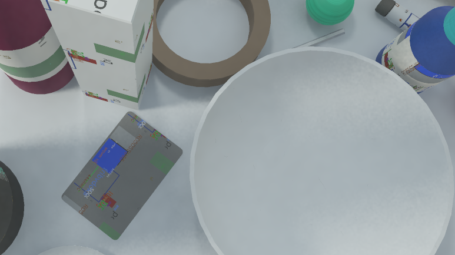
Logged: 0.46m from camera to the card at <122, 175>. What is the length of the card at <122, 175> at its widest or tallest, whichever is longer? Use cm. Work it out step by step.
Distance from the camera = 46.0 cm (given)
Endpoints: (87, 219), (156, 130)
Span in pixels = sqrt((156 - 87)^2 + (219 - 130)^2) = 113 px
Focal length: about 600 px
Actual span = distance from the camera * span in pixels / focal length = 46.0 * 113 / 600 = 8.7 cm
